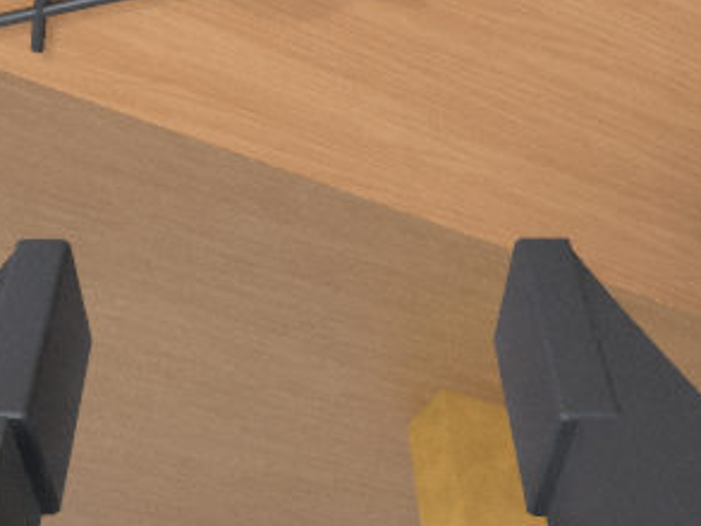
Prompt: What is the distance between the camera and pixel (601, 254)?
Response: 59.3 cm

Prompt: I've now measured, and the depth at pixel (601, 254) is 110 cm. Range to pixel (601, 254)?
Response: 110 cm

